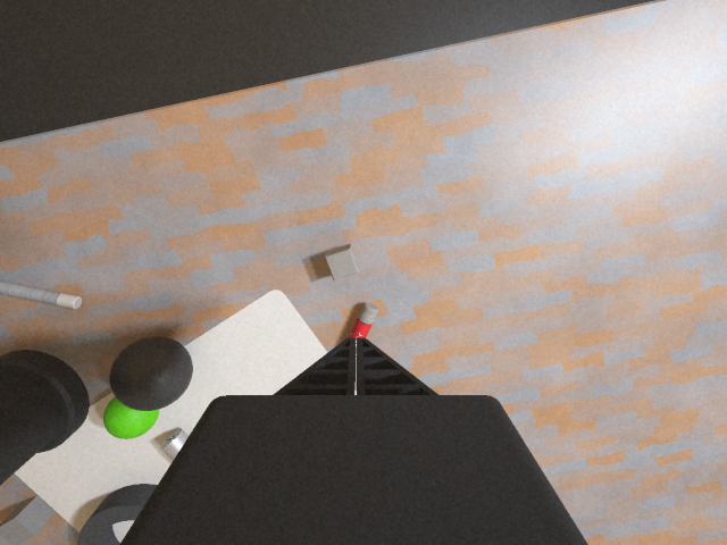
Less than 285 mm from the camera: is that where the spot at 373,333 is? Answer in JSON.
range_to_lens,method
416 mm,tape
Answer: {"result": false}
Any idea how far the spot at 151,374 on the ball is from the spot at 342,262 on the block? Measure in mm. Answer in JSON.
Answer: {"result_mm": 208}
